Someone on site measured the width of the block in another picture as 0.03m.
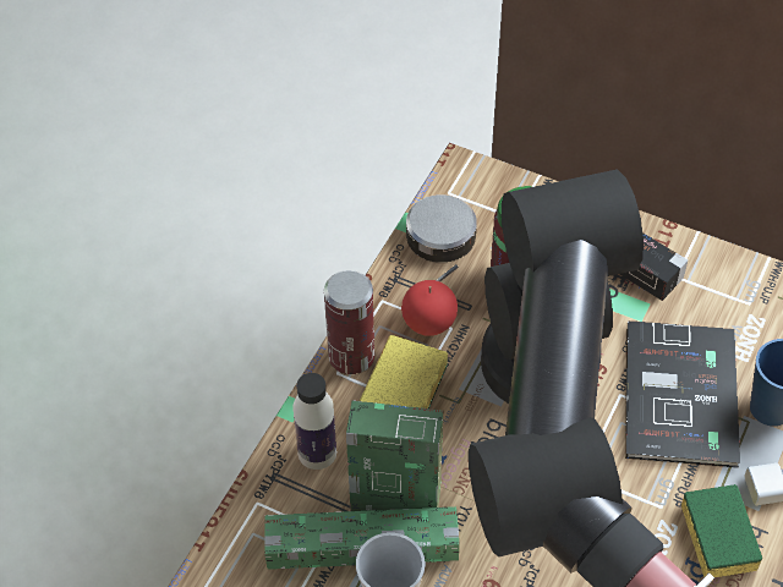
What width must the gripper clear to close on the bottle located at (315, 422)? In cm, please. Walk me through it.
Distance from the camera ≈ 154.8 cm
Endpoints: (295, 422), (333, 419)
Size in the image = √((333 - 295)² + (422 - 419)²) = 38 px
Focal length ≈ 1480 px
Actual size = distance from the camera × size in the image / focal length = 154.8 × 38 / 1480 = 4.0 cm
